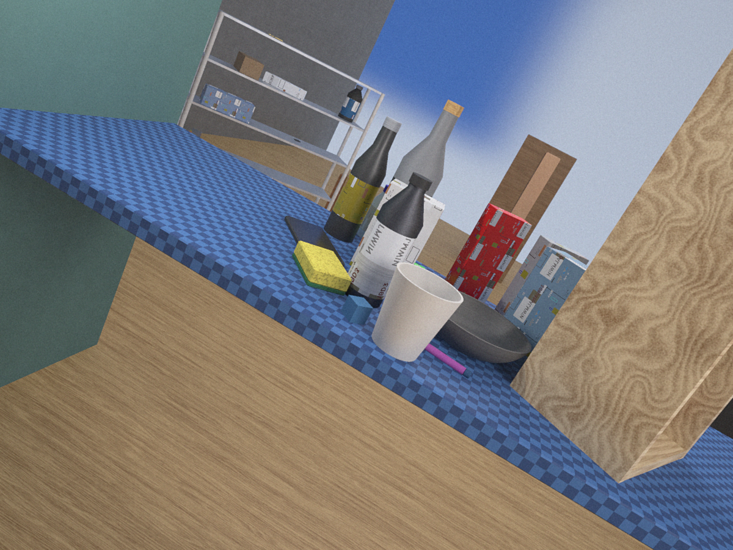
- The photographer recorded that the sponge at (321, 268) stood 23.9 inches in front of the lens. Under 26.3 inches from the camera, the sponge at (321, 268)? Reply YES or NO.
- YES.
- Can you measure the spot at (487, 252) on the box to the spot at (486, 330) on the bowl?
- It comes to 6.3 inches.
